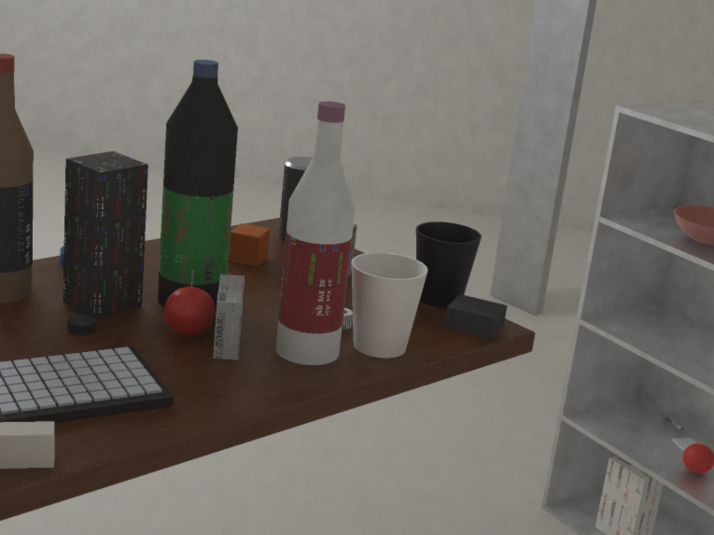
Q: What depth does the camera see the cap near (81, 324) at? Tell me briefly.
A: I'd estimate 137 cm.
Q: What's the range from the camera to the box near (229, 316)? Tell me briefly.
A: Close to 133 cm.
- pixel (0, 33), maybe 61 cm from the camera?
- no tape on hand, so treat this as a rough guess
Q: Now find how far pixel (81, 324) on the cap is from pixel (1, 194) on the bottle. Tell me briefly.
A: Roughly 19 cm in a straight line.
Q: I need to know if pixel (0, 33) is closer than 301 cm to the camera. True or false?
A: False.
